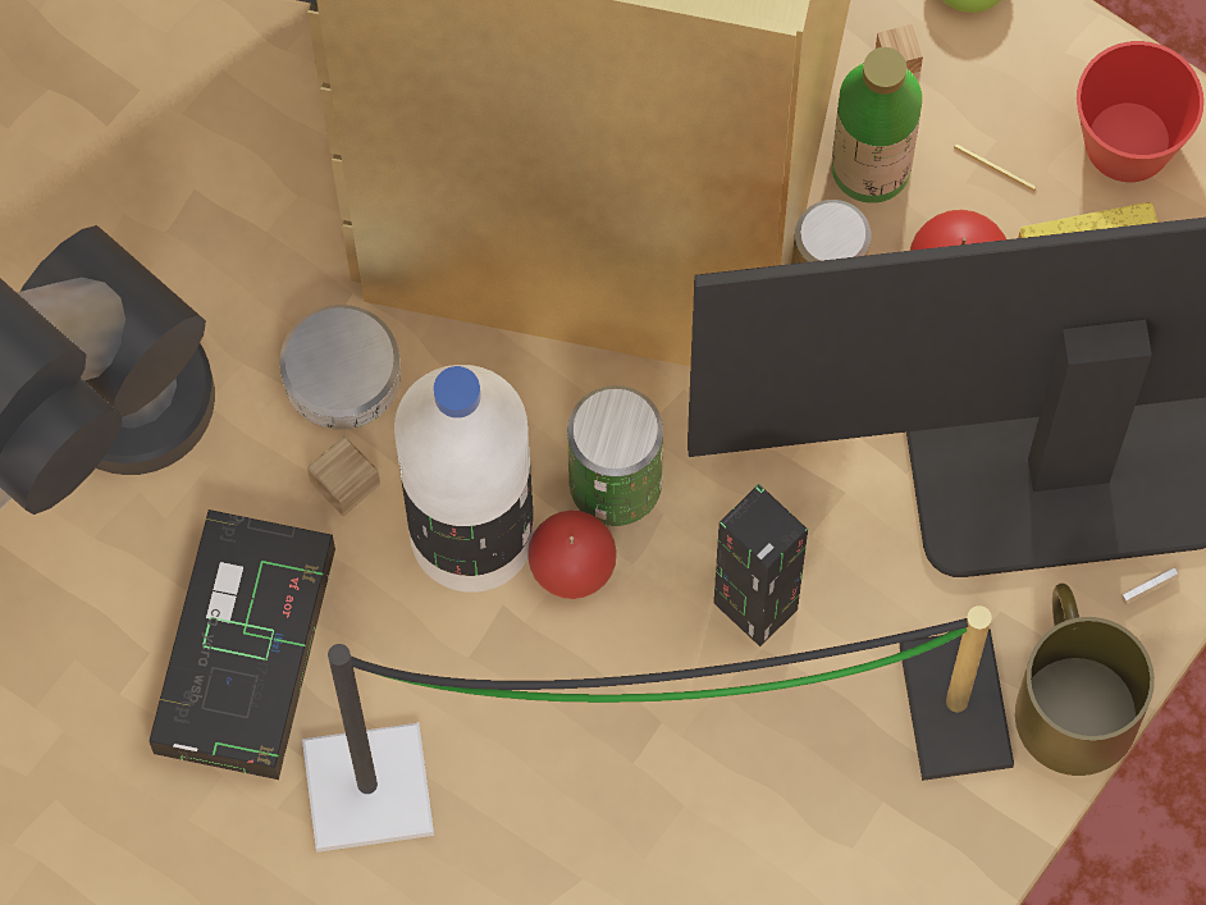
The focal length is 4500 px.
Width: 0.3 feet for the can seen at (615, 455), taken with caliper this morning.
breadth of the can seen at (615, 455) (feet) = 0.3
